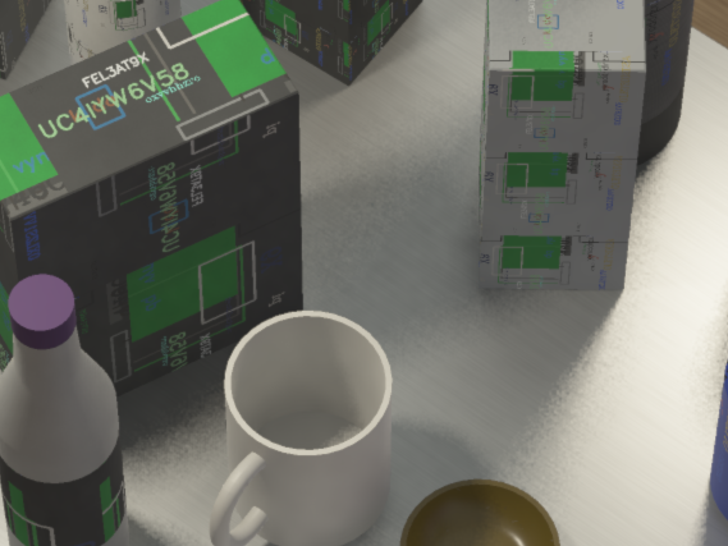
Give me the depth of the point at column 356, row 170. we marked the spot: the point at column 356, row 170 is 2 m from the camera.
2 m
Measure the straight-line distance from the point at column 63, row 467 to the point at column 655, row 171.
0.36 m
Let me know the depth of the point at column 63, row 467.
1.79 m
